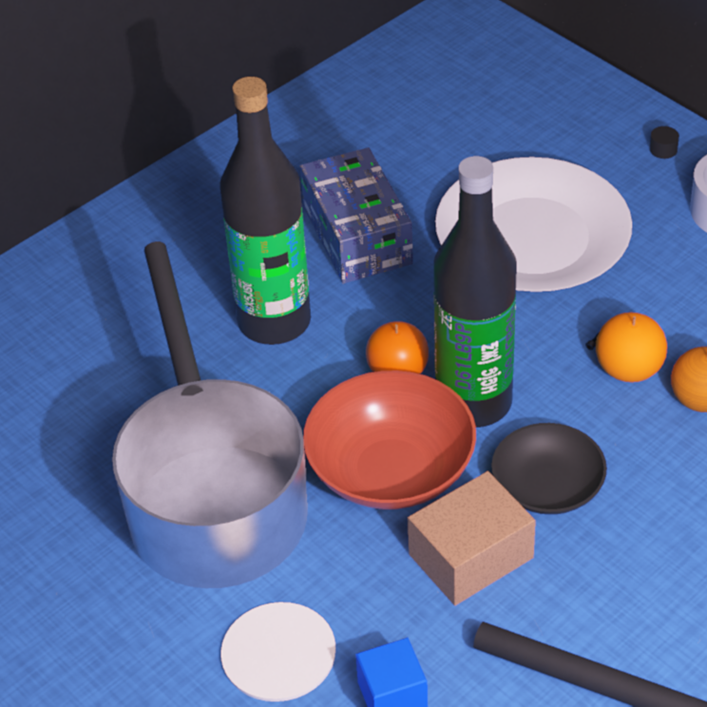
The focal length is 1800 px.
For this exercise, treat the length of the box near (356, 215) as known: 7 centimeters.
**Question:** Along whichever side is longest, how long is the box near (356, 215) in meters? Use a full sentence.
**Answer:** The longest visible dimension of the box near (356, 215) is 0.07 metres.

